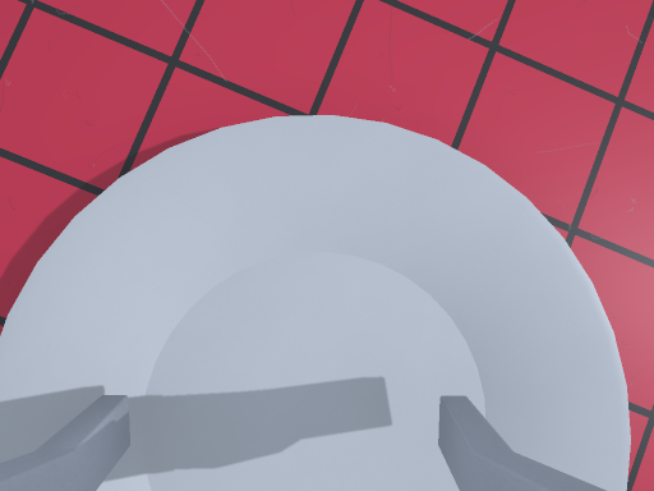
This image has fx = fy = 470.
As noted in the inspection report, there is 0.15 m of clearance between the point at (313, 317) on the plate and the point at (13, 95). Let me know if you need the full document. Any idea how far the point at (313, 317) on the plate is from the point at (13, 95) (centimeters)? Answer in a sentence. The distance from the point at (313, 317) on the plate to the point at (13, 95) is 15 cm.
